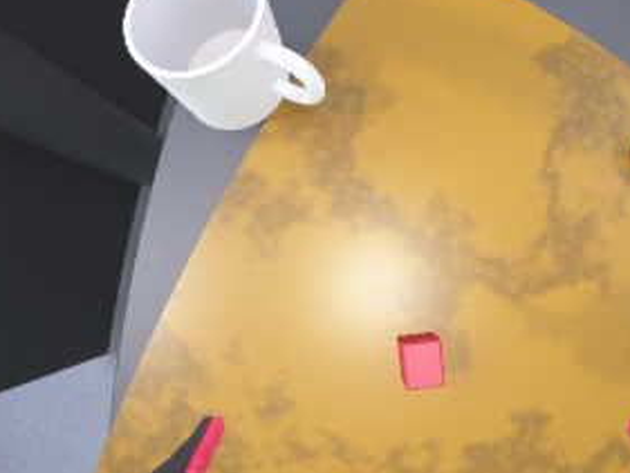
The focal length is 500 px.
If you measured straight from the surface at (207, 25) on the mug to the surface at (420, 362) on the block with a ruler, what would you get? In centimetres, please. roughly 26.3 centimetres
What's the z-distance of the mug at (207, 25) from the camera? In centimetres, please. Close to 32.6 centimetres.
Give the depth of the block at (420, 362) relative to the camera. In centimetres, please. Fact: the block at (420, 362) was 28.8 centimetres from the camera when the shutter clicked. 28.8 centimetres, as you mentioned.
